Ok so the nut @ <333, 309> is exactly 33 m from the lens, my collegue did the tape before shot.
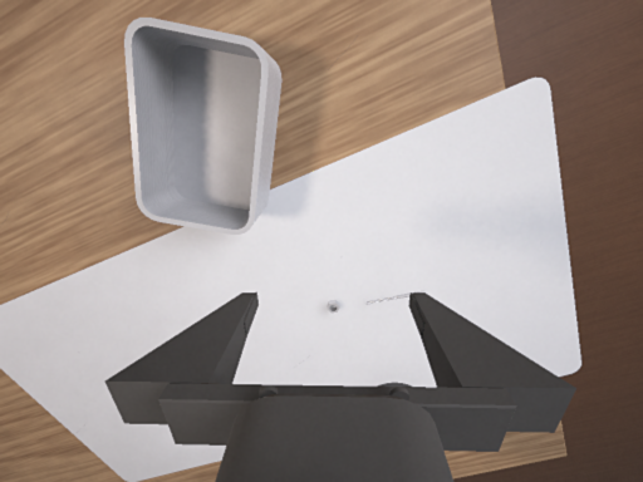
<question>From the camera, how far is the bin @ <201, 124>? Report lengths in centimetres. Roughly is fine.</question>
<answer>26 cm</answer>
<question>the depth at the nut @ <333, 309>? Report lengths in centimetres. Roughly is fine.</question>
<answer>33 m can't be right. It looks like about 33 cm.</answer>
